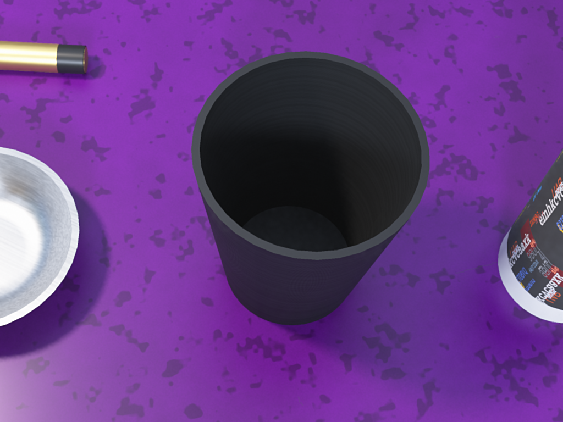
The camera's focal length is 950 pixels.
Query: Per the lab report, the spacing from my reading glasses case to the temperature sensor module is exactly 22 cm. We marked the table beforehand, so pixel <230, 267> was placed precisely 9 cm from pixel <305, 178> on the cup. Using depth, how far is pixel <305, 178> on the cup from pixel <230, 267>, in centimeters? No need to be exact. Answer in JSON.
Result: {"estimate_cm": 9}
